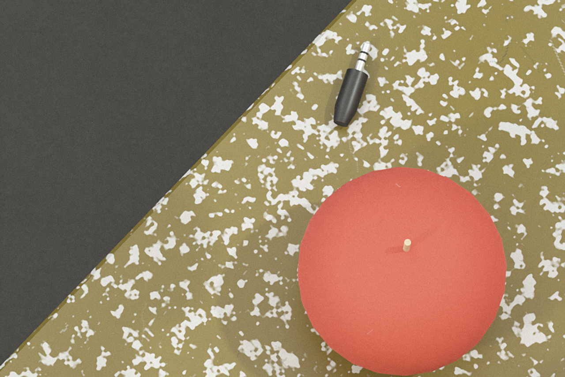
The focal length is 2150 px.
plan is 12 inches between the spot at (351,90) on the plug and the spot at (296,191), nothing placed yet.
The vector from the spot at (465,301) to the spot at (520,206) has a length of 3.6 inches.
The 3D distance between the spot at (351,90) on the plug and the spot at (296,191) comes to 1.9 inches.
